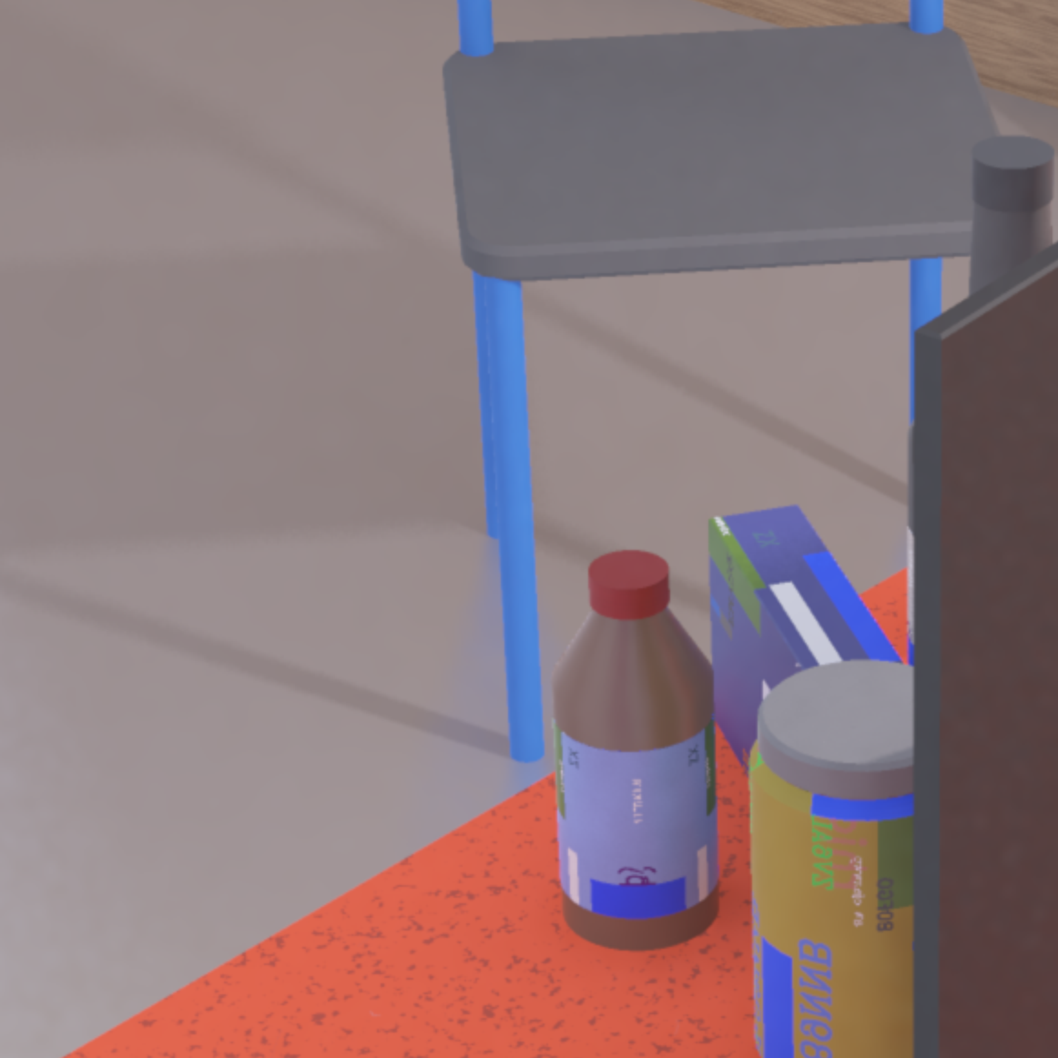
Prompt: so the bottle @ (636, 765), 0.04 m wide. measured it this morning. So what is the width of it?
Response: 0.04 m

